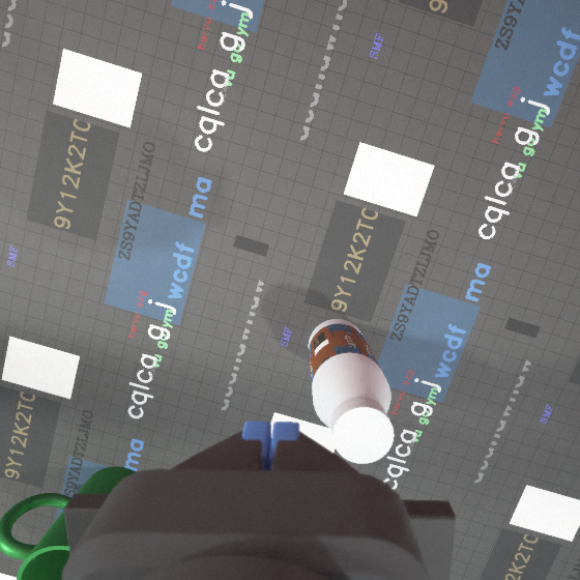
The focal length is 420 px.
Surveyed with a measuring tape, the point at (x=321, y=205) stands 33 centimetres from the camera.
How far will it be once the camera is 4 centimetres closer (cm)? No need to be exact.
29 centimetres
